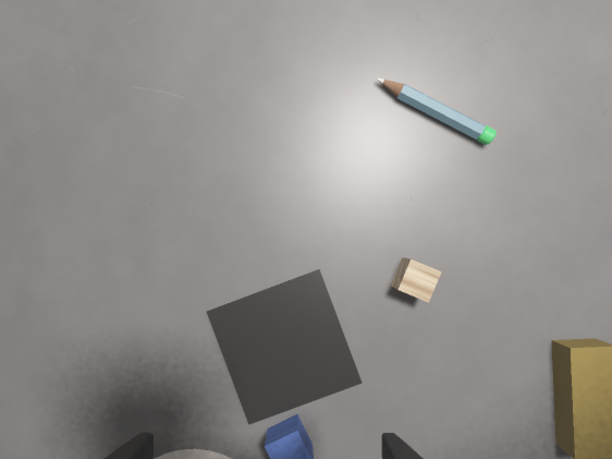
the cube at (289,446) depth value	0.25 m
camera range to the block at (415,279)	0.255 m
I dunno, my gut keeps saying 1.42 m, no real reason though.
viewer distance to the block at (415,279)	0.255 m
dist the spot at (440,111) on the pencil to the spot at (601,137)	0.113 m
